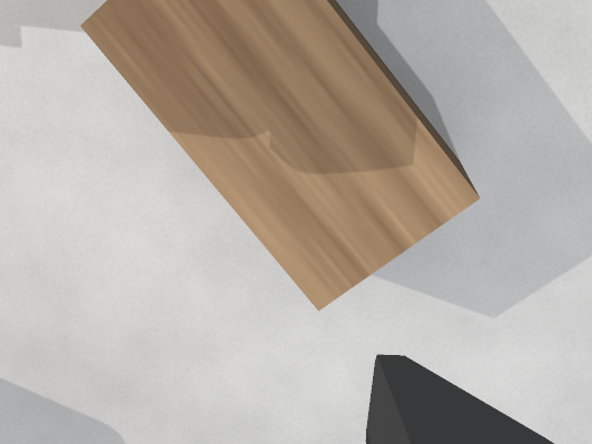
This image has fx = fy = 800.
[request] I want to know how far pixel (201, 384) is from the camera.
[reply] 0.27 meters
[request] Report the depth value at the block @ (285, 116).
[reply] 0.2 meters
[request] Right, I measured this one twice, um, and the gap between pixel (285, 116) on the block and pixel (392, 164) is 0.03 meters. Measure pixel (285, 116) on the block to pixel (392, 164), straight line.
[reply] 0.03 meters
